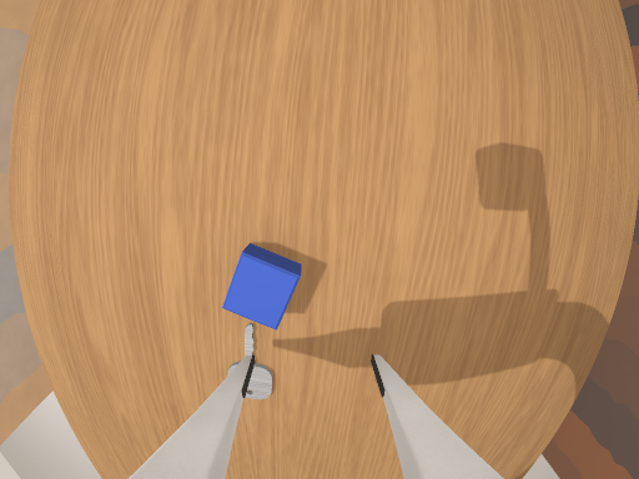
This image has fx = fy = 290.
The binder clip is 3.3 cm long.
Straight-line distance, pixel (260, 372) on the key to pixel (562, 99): 26.8 cm.
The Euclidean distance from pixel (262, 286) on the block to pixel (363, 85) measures 11.1 cm.
